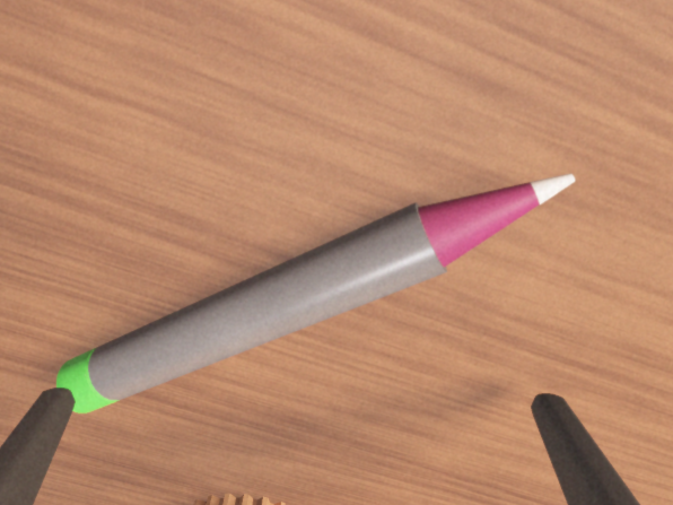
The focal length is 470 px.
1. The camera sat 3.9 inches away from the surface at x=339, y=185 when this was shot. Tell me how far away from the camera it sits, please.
3.9 inches
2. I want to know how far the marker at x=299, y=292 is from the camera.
approx. 3.8 inches
